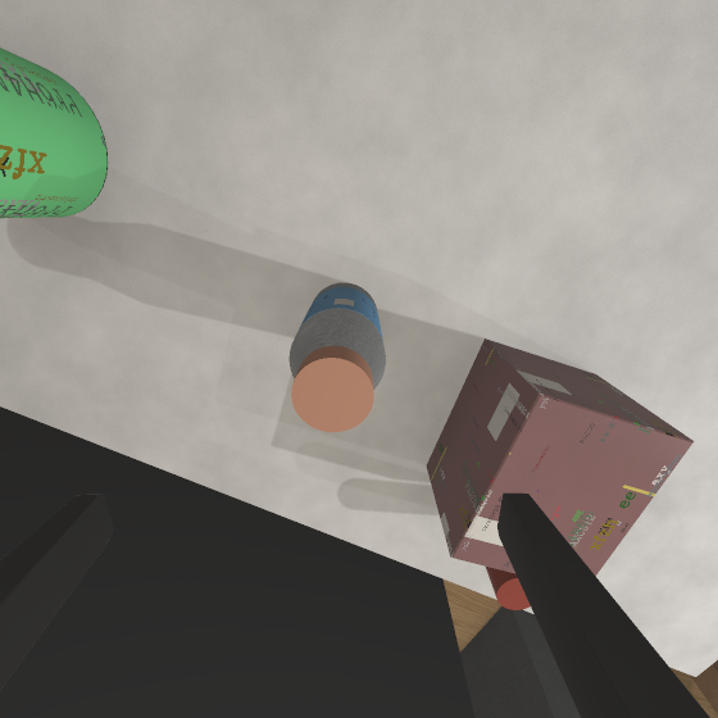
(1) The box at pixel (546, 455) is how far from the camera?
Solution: ~188 mm
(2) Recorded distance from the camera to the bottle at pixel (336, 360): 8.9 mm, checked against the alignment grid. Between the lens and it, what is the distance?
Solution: I think there's been a mix-up: it looks like 136 mm, not 8.9 mm.
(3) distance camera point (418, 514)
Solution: ~305 mm
